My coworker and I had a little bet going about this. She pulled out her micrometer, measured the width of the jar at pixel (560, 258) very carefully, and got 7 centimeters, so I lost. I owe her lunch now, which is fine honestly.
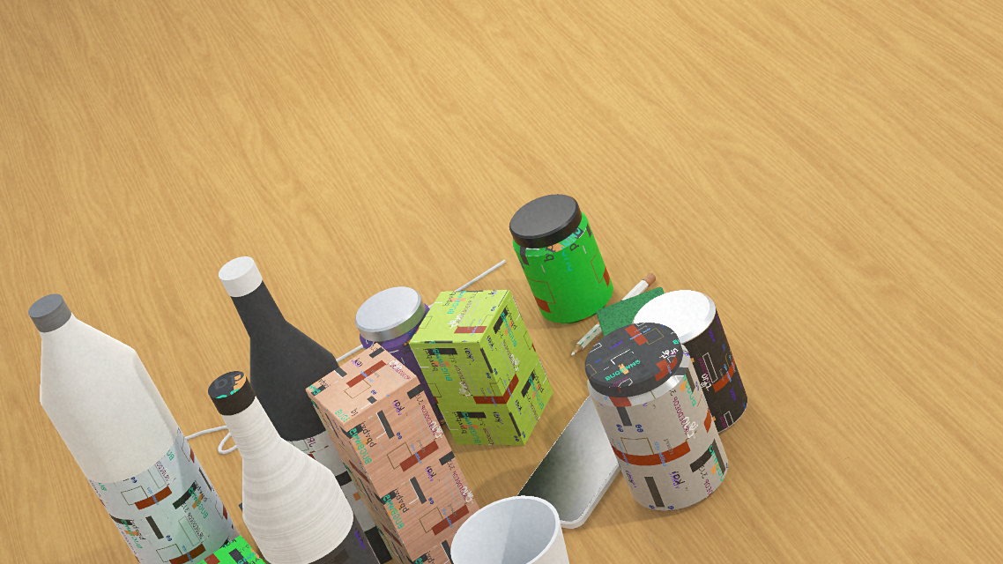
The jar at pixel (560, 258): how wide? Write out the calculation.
Real size ≈ 7.0 cm, as given
Answer: 7.0 cm
